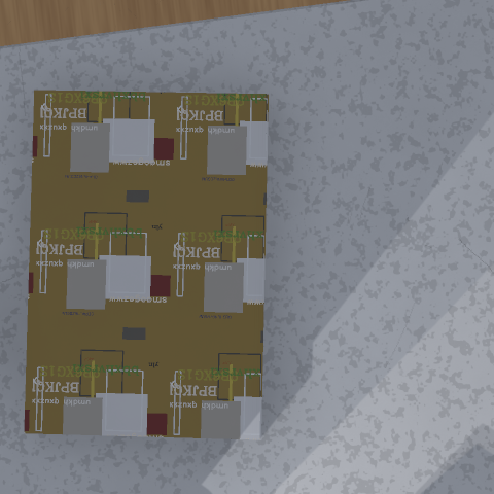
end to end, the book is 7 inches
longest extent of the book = 7 inches
